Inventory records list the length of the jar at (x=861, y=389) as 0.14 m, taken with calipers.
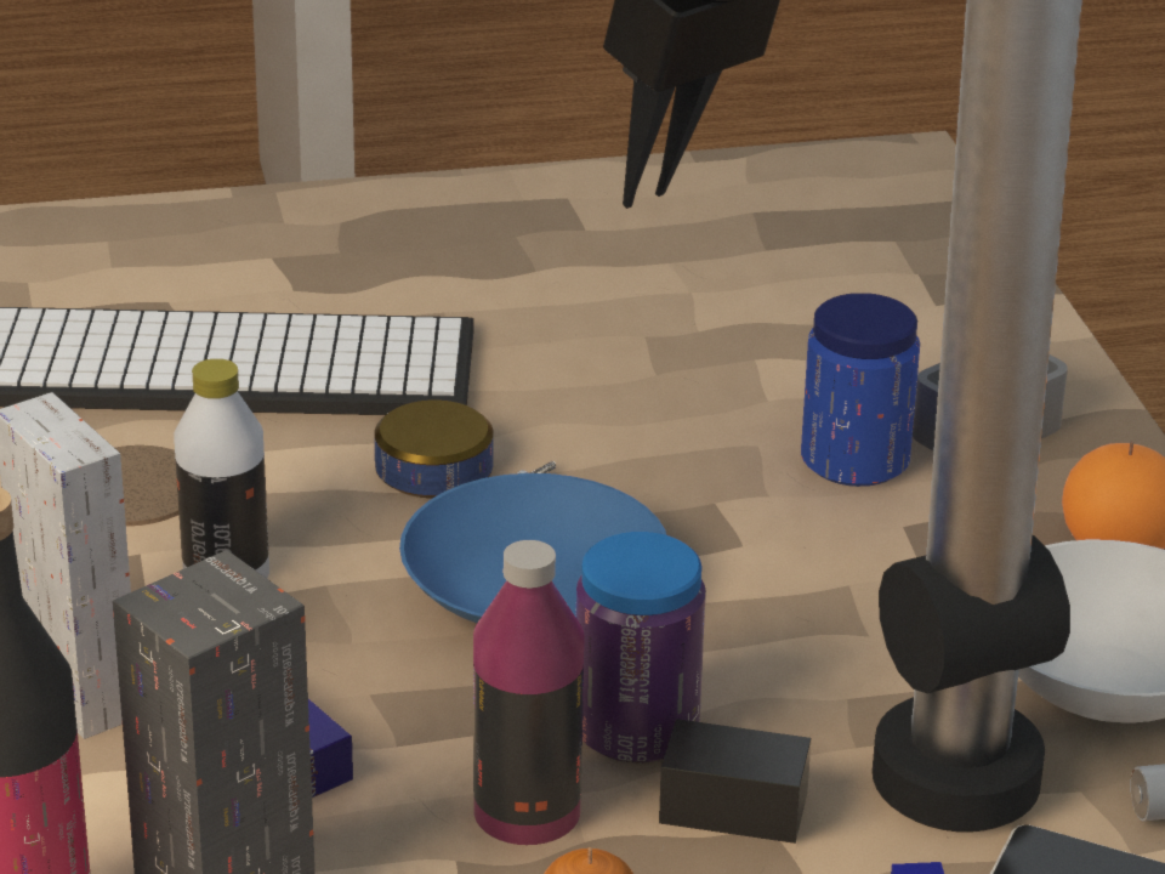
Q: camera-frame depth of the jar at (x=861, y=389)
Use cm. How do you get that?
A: Actual size ≈ 14.0 cm, as given
Edges: (854, 486), (867, 293)
Size in pixels = √((867 - 854)² + (486 - 293)²) = 193 px
Focal length ≈ 2960 px
Distance from the camera = focal length · actual size / size in pixels = 2960 · 14.0 / 193 = 214.7 cm
